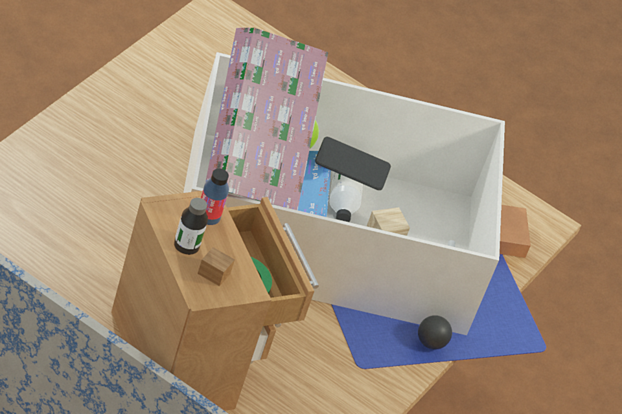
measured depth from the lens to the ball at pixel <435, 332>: 4.49 metres
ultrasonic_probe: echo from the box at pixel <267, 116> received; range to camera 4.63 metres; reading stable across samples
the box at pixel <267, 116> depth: 4.63 metres
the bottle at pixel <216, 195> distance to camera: 4.36 metres
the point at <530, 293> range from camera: 5.94 metres
